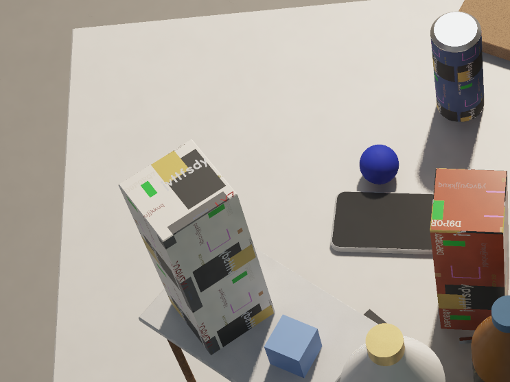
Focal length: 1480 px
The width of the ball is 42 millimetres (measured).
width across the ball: 42 millimetres.
